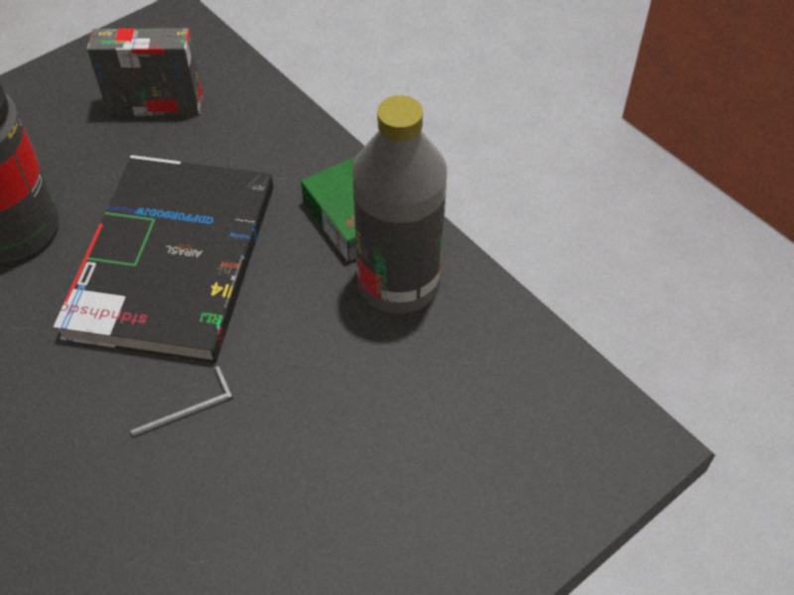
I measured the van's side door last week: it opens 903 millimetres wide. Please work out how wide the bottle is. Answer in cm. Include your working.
Distance from the camera ≈ 70.5 cm
Endpoints: (353, 204), (445, 204)
Size in the image = 445 - 353 = 92 px
Focal length ≈ 1000 px
Real size = distance from the camera * size in the image / focal length = 70.5 * 92 / 1000 = 6.5 cm
